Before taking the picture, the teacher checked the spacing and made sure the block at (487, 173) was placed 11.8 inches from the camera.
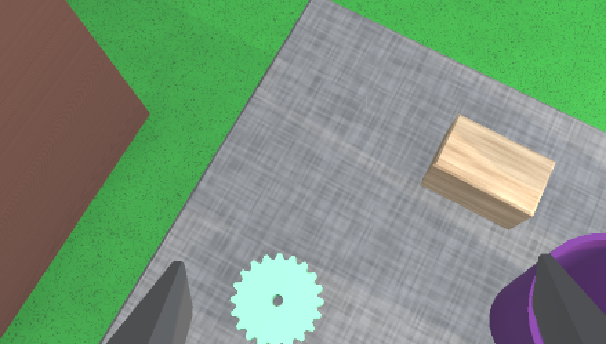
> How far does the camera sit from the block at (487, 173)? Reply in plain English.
The block at (487, 173) is at a depth of 11.8 inches.
